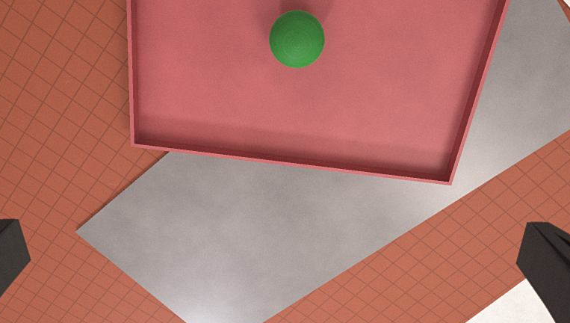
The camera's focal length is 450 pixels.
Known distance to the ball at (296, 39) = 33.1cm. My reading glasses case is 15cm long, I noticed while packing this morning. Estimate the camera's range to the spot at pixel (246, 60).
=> Approx. 38.2cm
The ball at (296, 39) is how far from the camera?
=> 33.1cm
